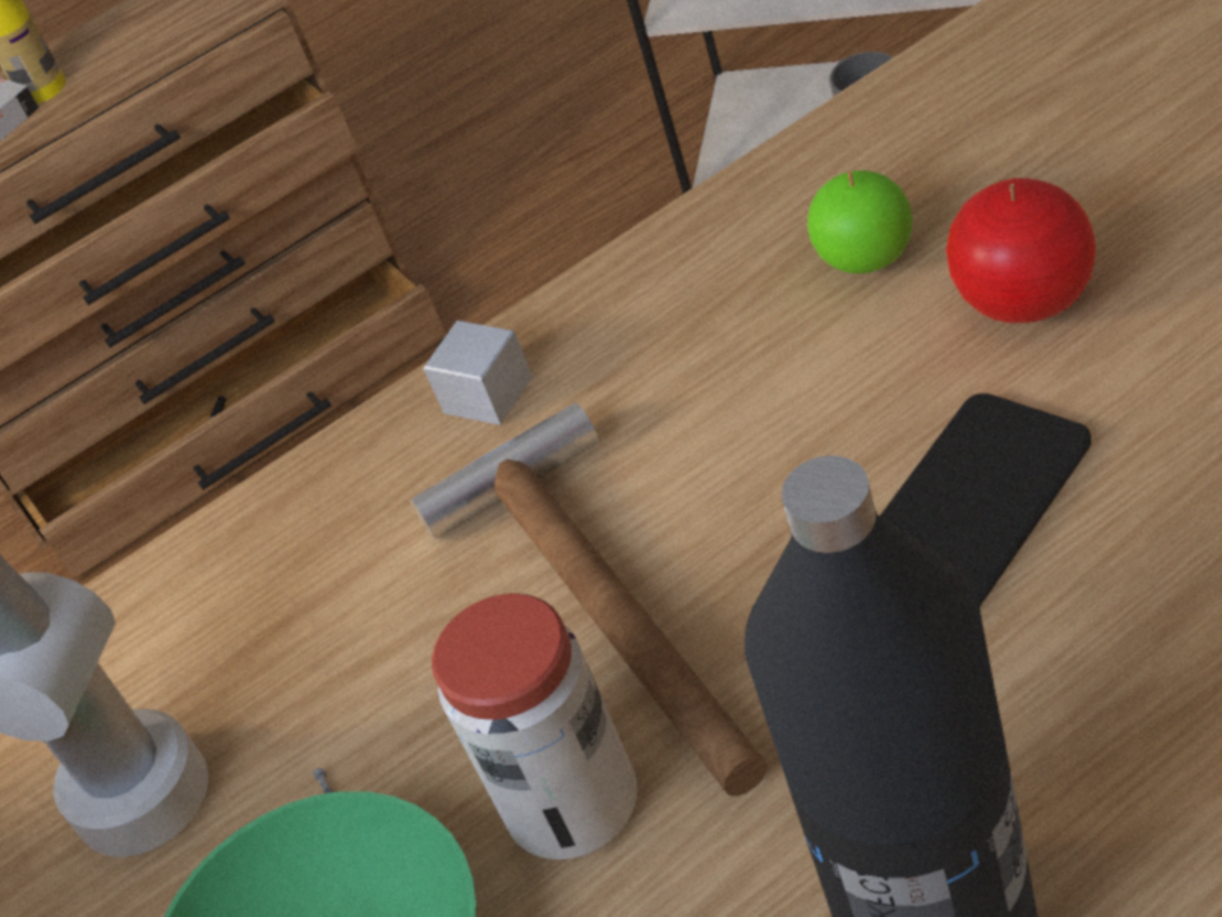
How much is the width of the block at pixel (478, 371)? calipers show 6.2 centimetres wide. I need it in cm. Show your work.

Real size = 6.2 cm (from the question)
So the width is 6.2 cm.
